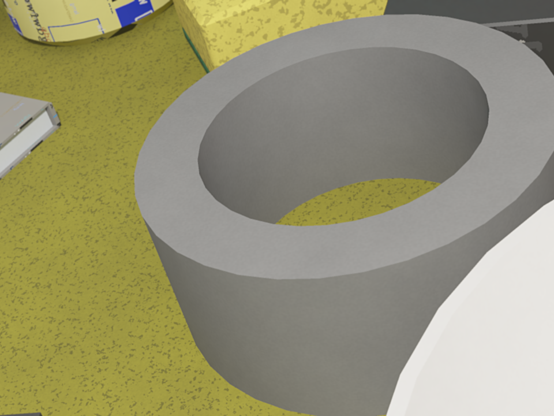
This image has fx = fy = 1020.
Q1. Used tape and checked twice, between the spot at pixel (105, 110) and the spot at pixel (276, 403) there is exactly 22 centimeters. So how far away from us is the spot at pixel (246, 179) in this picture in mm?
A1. That's 377 millimetres.

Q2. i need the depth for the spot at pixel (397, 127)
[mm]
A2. 385 millimetres from the camera.

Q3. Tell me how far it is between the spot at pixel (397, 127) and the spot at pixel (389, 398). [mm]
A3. Straight line: 117 millimetres.

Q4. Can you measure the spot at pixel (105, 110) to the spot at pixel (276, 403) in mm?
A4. 220 millimetres

